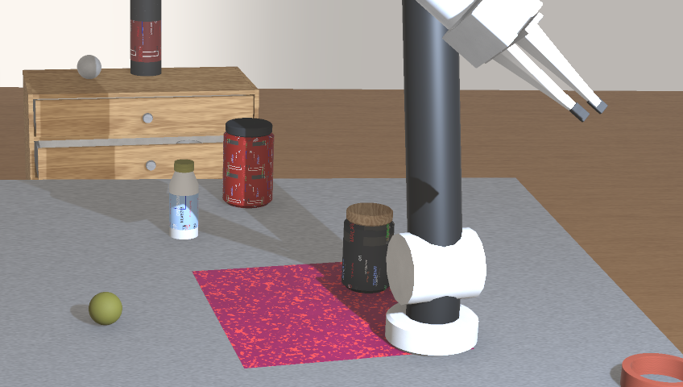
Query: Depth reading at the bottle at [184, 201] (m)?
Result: 2.08 m
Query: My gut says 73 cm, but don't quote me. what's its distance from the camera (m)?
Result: 2.08 m
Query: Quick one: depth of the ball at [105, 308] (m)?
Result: 1.74 m
